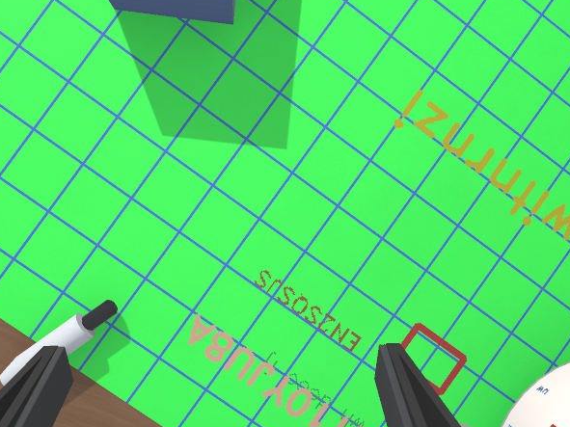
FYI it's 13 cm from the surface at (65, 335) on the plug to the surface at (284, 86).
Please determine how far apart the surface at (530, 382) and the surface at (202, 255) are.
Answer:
roughly 15 cm
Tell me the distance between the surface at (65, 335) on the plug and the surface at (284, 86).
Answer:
13 cm
